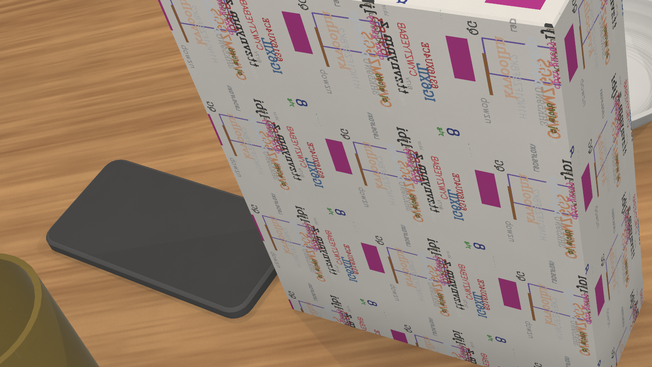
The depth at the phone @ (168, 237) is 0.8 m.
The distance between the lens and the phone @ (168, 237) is 0.8 m.
